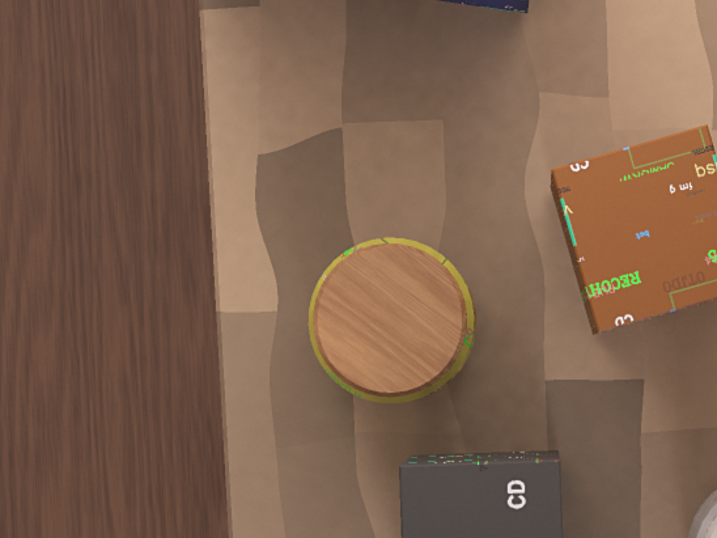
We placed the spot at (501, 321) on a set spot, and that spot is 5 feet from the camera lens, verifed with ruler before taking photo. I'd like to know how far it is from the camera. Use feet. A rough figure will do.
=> 5 feet
